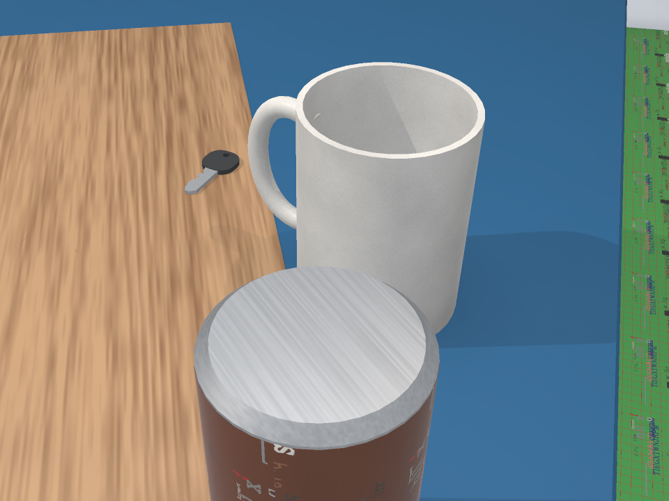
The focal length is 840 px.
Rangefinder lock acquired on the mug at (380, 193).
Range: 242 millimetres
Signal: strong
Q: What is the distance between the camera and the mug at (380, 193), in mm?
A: 242
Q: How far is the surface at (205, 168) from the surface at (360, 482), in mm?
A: 227
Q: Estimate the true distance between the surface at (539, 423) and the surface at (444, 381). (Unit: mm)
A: 32
